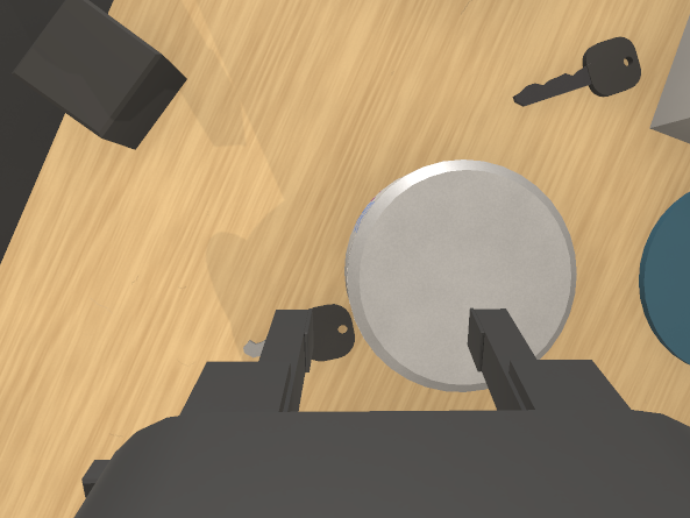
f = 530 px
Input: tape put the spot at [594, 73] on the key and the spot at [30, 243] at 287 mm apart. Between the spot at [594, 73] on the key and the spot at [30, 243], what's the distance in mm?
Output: 287 mm
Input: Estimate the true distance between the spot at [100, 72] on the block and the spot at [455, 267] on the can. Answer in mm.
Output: It comes to 164 mm.
